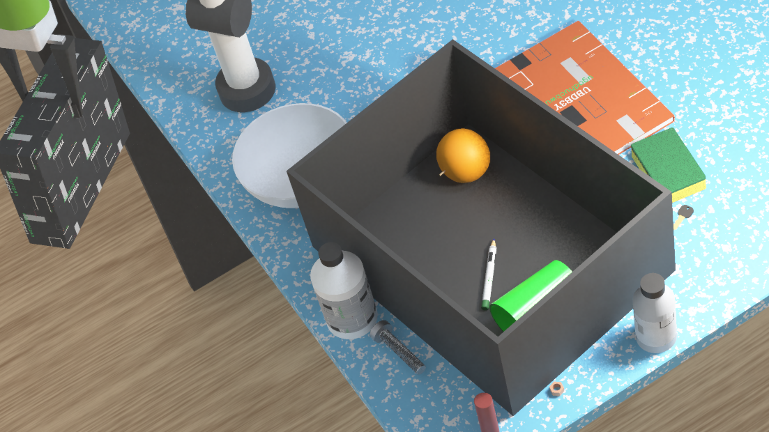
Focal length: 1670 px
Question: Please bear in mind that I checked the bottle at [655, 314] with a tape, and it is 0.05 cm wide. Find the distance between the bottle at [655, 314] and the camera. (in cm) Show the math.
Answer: 0.05 cm can't be right, so I'll go by the picture.
Real size ≈ 5.1 cm
Opposite edges: (634, 314), (675, 311)
Size in pixels = √((675 − 634)² + (314 − 311)²) = 41 px
Depth = focal length × real size / size in pixels = 1670 × 5.1 / 41 = 207.7 cm
